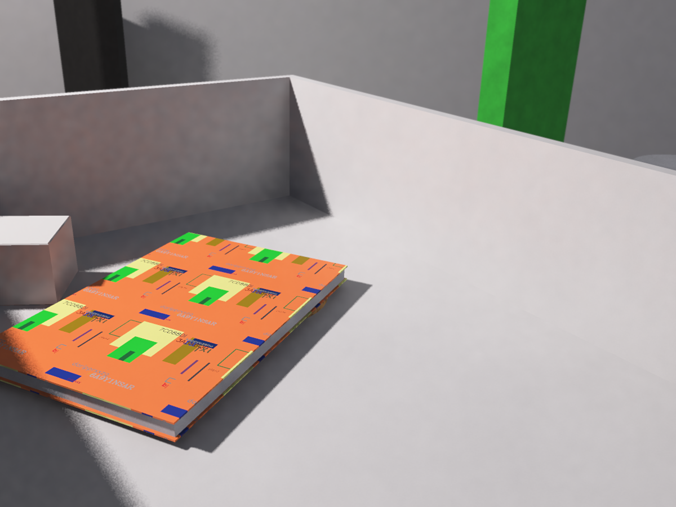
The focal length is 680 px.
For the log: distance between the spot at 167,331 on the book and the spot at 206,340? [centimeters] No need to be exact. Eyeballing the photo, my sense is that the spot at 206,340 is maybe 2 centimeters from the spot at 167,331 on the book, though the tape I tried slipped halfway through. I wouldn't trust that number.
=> approx 3 centimeters
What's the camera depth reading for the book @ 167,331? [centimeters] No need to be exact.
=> Depth: 40 centimeters.
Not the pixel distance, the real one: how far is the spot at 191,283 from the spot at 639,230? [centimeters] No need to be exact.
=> They're about 28 centimeters apart.
